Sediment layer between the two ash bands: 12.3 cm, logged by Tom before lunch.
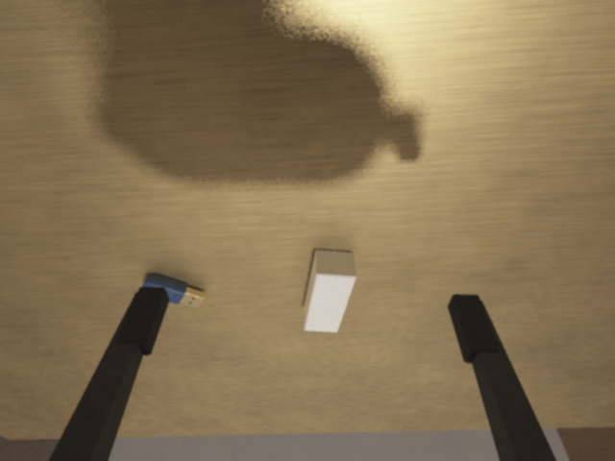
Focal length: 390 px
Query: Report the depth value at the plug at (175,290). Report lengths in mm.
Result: Approx. 229 mm.
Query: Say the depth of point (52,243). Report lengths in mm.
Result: Approx. 211 mm.
